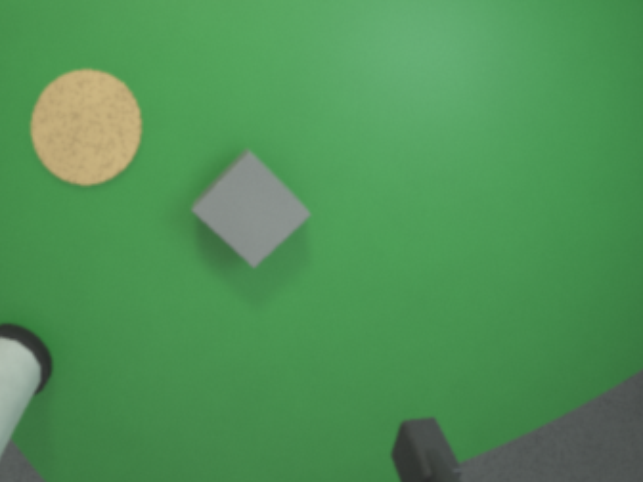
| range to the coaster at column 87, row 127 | 34cm. |
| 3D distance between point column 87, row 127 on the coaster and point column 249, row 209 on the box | 16cm. |
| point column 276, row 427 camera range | 49cm. |
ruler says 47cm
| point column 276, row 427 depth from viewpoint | 47cm. |
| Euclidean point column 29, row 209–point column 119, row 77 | 15cm. |
